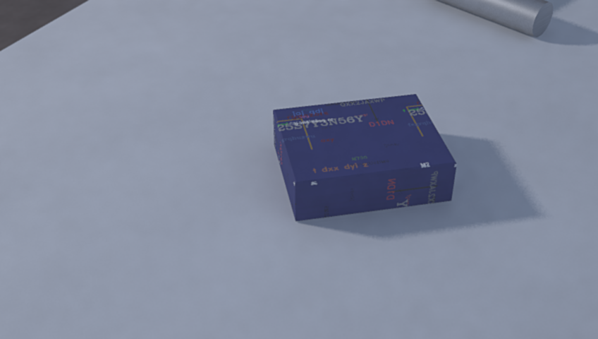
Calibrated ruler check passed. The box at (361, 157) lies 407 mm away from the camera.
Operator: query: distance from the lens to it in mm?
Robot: 407 mm
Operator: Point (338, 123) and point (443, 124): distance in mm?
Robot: 82 mm
